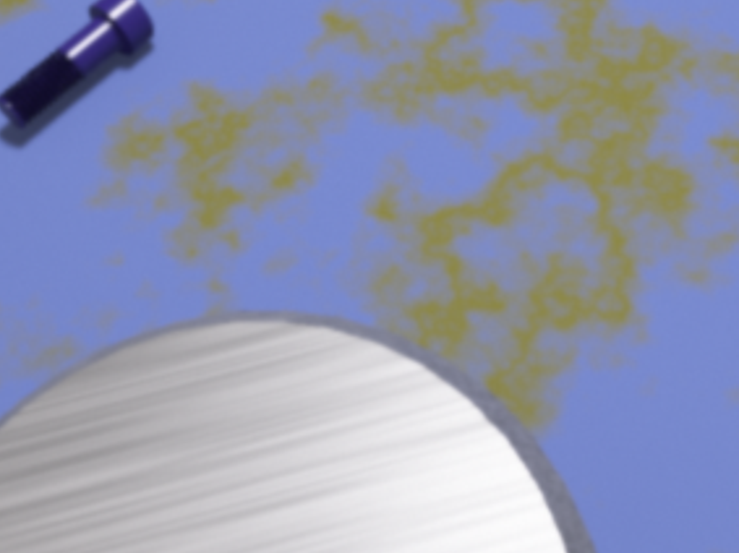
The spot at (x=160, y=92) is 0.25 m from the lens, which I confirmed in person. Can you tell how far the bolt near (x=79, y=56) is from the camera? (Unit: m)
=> 0.244 m.
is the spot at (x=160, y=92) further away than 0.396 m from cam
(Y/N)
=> N.
